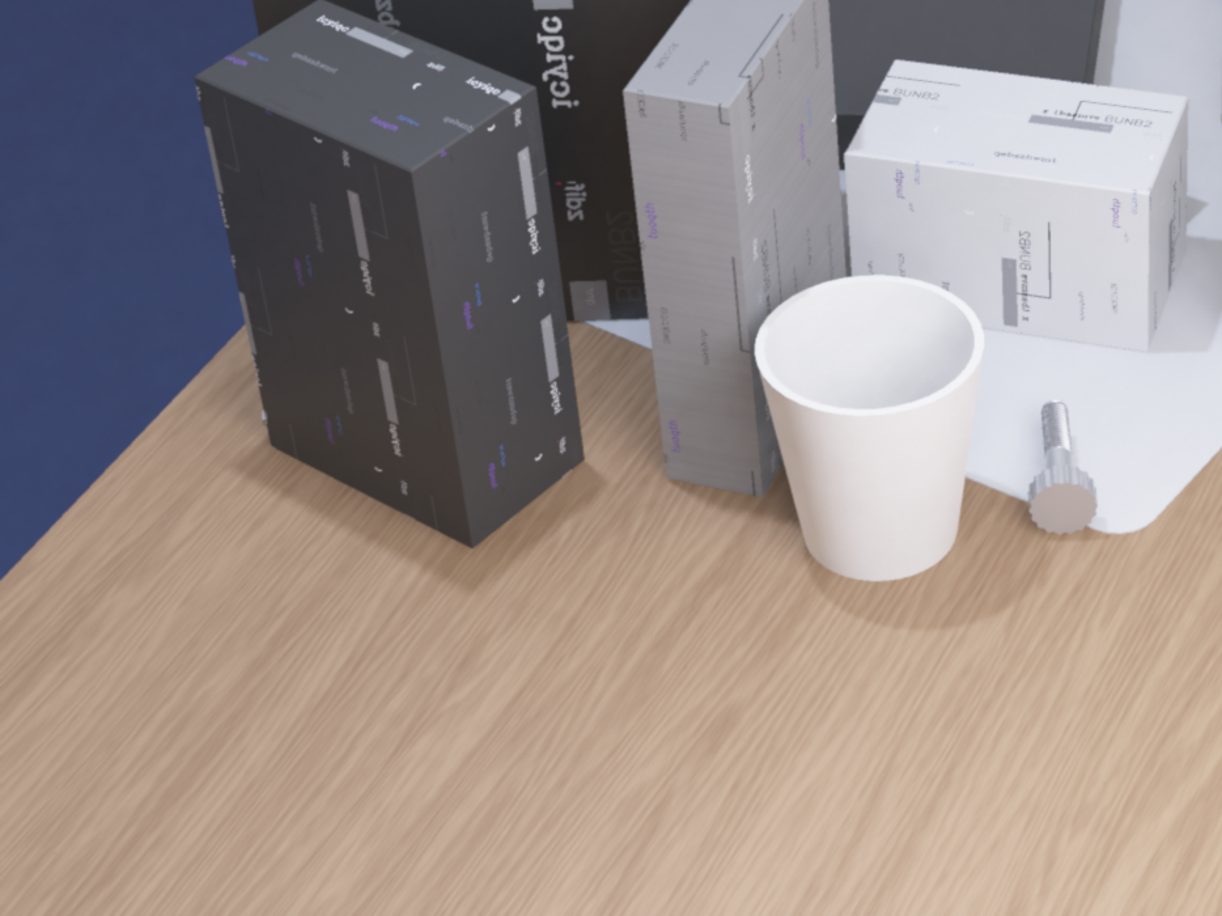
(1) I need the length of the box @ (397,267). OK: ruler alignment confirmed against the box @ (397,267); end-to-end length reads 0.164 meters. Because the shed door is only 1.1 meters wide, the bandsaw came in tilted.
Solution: Along its longest axis, the box @ (397,267) measures 0.164 meters.
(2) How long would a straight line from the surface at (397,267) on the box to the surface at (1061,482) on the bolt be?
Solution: The distance from the surface at (397,267) on the box to the surface at (1061,482) on the bolt is 0.207 meters.
